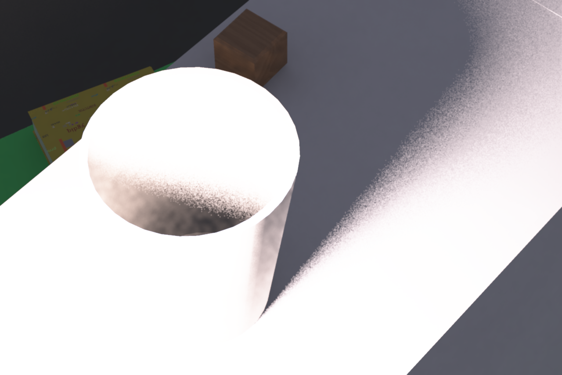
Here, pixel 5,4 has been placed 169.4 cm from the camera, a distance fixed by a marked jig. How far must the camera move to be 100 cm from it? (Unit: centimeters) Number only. 69.4
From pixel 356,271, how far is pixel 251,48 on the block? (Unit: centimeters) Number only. 11
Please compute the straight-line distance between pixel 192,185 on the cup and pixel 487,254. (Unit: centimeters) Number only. 12.3
